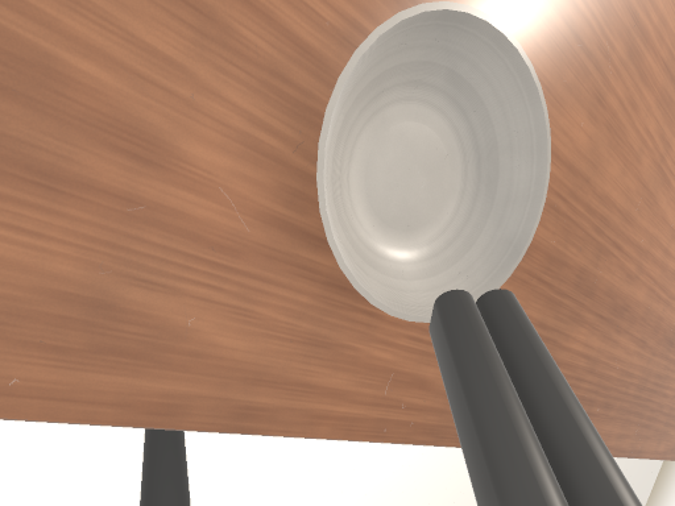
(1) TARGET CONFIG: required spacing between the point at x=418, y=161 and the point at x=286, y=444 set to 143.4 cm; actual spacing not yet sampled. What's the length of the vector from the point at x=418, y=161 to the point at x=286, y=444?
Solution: 125.2 cm
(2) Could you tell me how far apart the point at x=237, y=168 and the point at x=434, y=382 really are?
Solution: 19.7 cm
